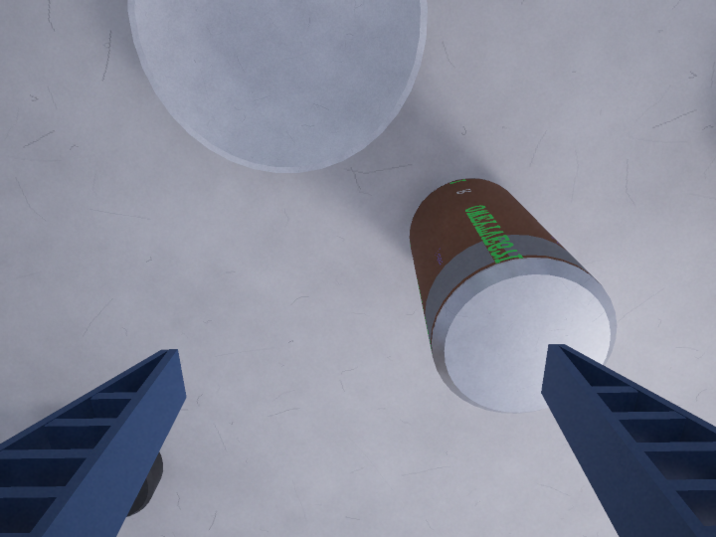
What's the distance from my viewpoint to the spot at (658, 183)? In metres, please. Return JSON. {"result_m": 0.267}
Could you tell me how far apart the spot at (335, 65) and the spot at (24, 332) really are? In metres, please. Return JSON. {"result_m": 0.268}
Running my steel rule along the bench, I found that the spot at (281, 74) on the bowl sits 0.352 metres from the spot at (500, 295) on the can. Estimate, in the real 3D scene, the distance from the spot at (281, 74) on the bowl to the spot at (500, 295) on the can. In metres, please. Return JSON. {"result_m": 0.352}
